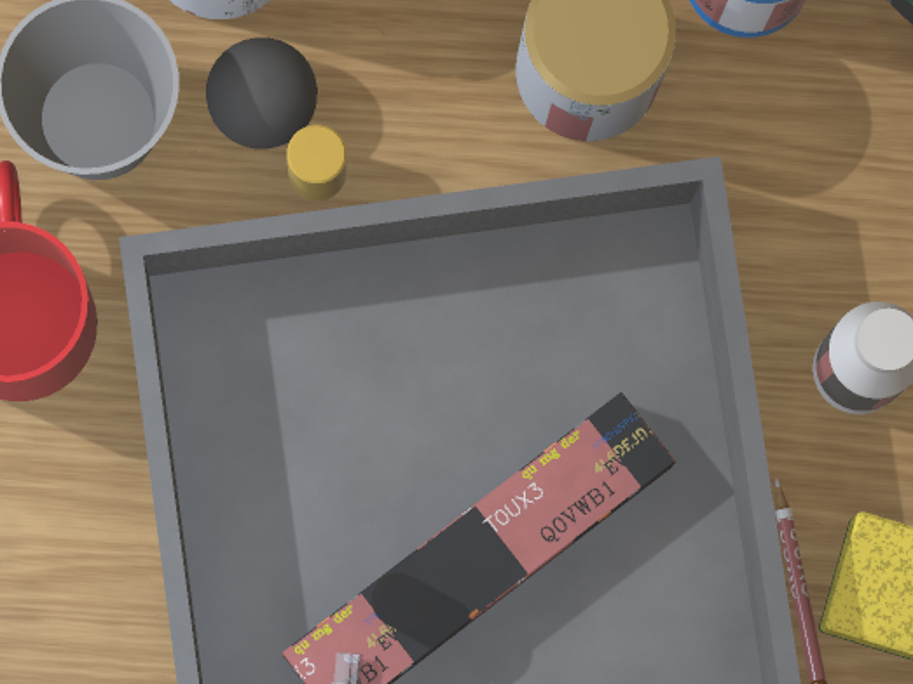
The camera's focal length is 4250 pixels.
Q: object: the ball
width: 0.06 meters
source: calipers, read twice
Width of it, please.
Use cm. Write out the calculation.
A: Real span = 6.0 cm (as stated)
Answer: 6.0 cm
